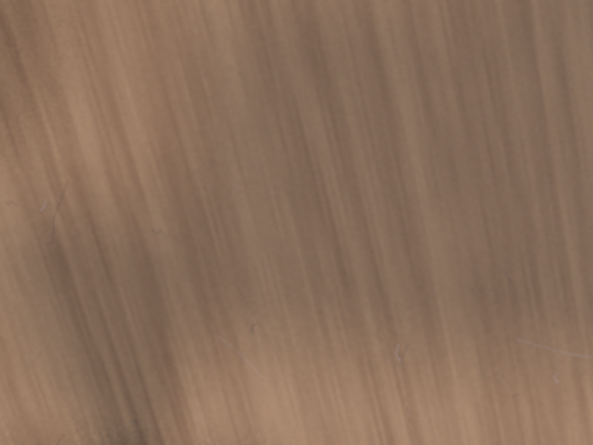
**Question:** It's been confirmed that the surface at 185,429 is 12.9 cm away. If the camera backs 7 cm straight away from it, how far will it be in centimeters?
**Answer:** 19.9 cm

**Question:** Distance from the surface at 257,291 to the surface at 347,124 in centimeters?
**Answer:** 3.4 cm

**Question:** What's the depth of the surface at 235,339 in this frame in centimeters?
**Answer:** 12.5 cm

